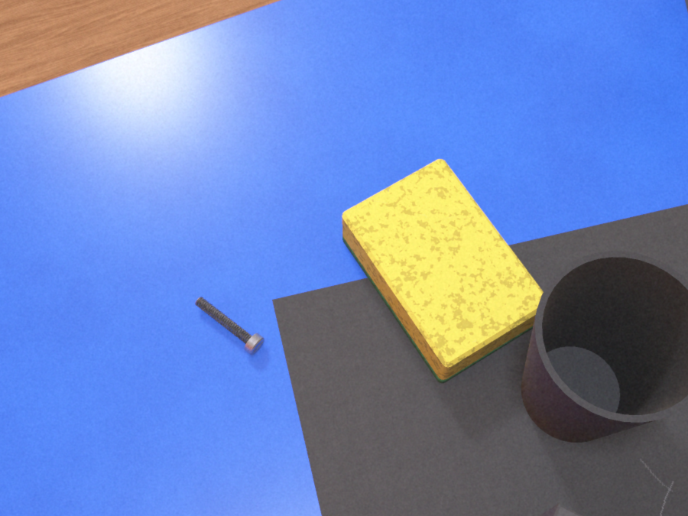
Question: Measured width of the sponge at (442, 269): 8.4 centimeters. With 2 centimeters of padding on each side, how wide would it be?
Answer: 12.4 centimeters

